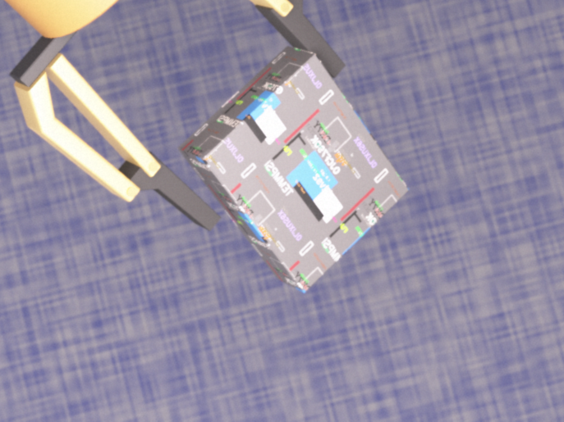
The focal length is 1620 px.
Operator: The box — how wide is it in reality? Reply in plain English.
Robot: Around 0.078 m, I'd say.
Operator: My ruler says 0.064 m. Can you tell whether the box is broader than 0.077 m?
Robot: nope
